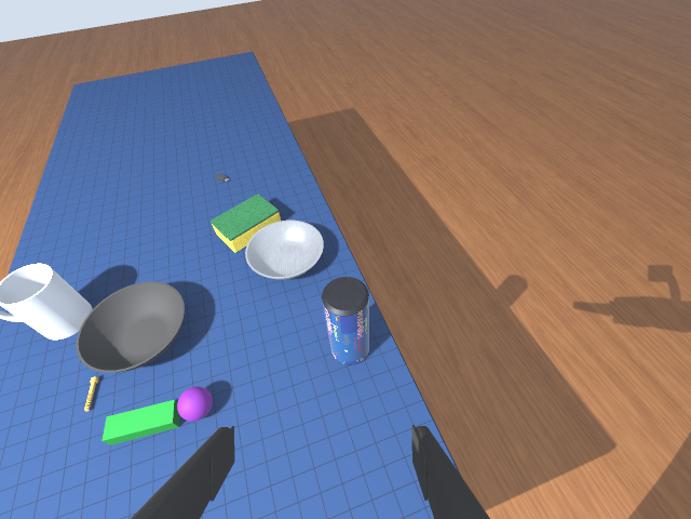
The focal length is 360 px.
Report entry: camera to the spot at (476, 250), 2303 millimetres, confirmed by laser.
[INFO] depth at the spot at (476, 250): 2303 millimetres.
